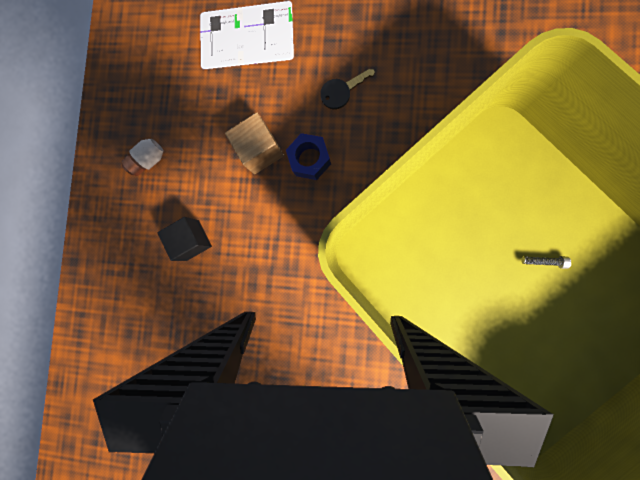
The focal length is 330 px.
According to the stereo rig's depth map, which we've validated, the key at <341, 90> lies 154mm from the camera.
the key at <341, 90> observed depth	154mm
